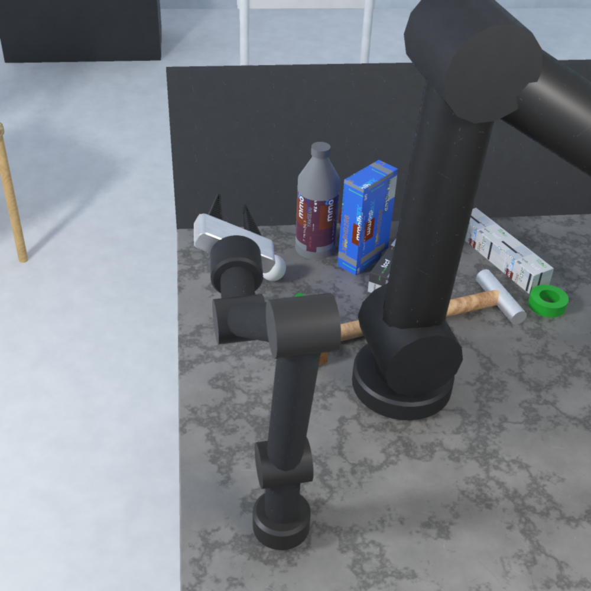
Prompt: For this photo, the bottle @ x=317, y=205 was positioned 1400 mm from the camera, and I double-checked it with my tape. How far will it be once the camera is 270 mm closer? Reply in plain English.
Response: That comes to 1130 mm.

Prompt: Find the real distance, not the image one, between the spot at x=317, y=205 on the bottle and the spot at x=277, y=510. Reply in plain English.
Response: Straight line: 564 mm.

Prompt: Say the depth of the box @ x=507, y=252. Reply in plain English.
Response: That's 1437 mm.

